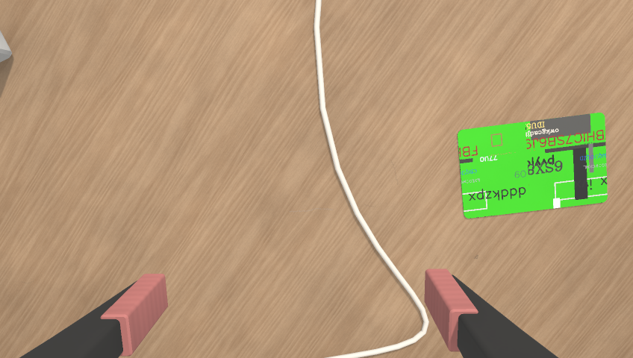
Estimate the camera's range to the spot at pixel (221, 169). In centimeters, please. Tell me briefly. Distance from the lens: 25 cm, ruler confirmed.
25 cm from the camera.
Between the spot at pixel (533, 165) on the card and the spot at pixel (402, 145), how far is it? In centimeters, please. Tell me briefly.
I get 7.9 cm.
